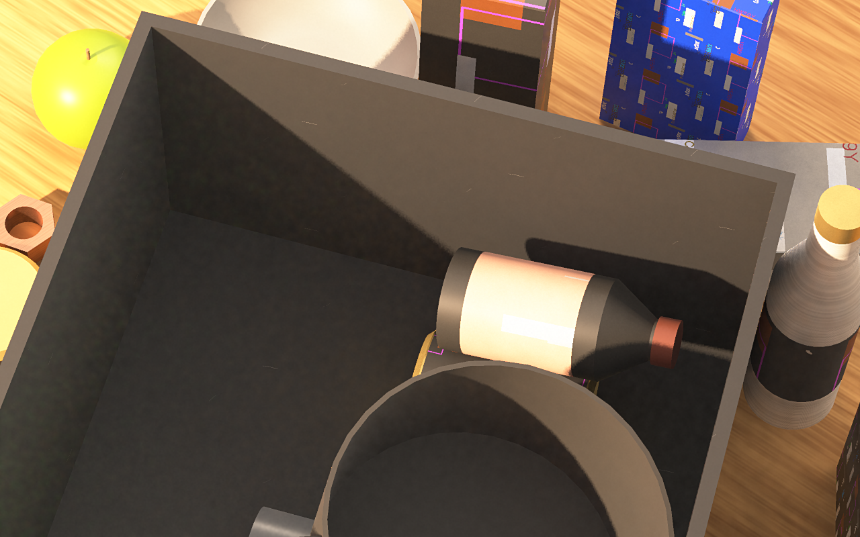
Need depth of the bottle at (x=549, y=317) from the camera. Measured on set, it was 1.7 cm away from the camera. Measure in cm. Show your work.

1.7 cm can't be right, so I'll go by the picture.
True size ≈ 14.7 cm
Opposite edges: (440, 295), (680, 345)
Size in pixels = √((680 − 440)² + (345 − 295)²) = 245 px
Focal length ≈ 2860 px
Distance = focal length × true size / size in pixels = 2860 × 14.7 / 245 = 171.6 cm
